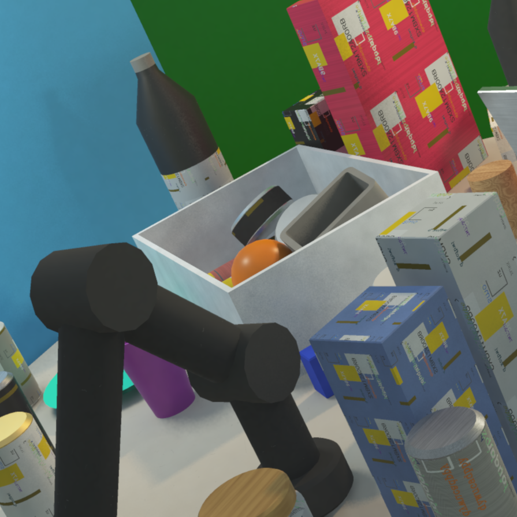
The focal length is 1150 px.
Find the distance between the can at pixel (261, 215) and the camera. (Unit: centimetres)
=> 140.9 cm
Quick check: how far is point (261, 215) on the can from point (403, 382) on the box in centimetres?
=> 69.6 cm
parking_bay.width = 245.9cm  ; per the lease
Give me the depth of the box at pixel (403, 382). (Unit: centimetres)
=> 73.2 cm
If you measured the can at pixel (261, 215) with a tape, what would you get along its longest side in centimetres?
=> 8.3 cm
